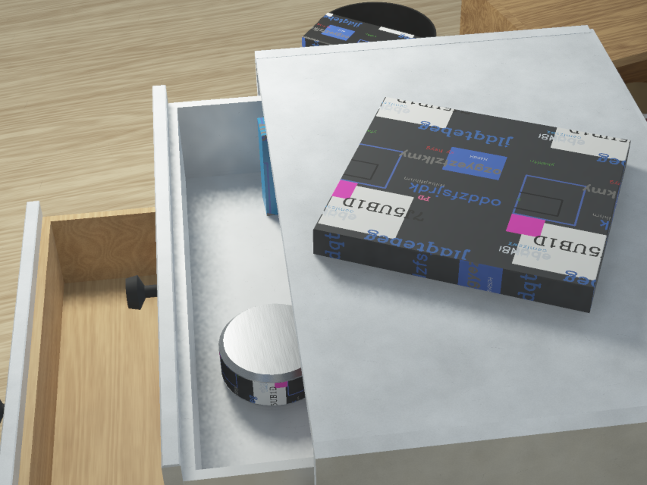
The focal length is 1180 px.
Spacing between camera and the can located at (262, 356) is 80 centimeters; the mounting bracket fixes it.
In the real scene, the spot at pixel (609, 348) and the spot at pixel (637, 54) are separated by 54.2 centimeters, point to point.
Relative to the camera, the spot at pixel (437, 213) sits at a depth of 76.5 centimeters.
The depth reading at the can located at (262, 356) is 80 centimeters.
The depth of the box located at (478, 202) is 77.3 centimeters.
